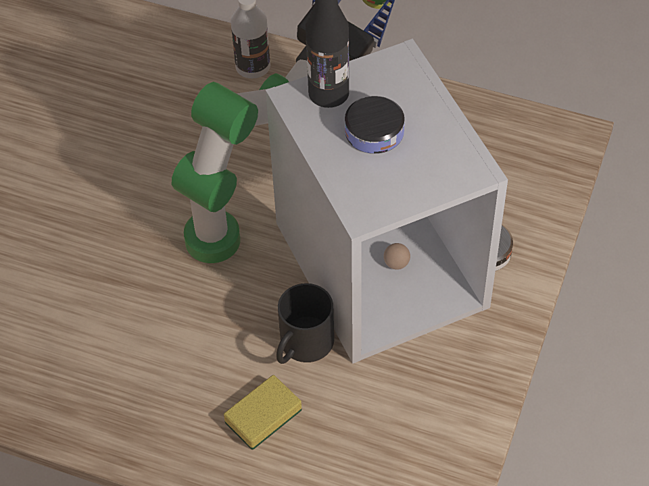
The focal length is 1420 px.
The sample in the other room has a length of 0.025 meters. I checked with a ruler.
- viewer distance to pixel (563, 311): 3.17 meters
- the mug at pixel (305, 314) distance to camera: 2.24 meters
